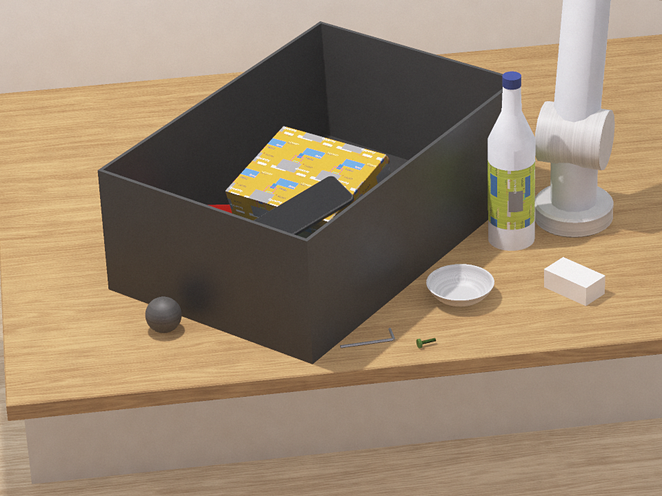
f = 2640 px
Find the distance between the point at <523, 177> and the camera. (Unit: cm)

421 cm from the camera.

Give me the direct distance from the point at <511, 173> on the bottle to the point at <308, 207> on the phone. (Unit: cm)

Somewhere around 35 cm.

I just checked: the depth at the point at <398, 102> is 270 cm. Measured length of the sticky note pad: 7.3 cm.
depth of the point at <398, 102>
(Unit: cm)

Depth: 270 cm.

